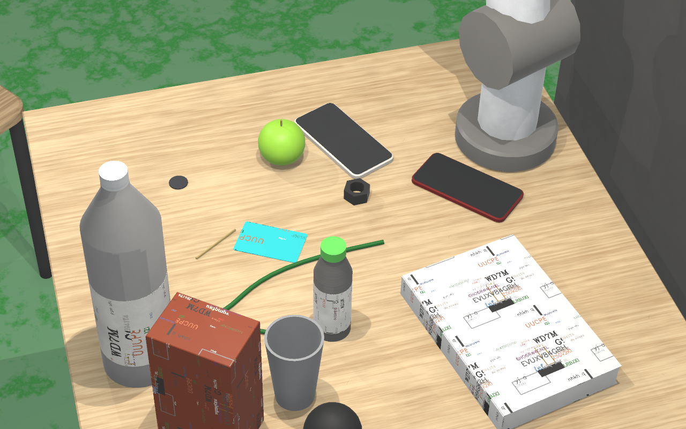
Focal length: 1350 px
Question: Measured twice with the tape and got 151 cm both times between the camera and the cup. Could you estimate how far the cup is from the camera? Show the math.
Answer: Distance = 151.0 cm (from the question)
Answer: 151.0 cm
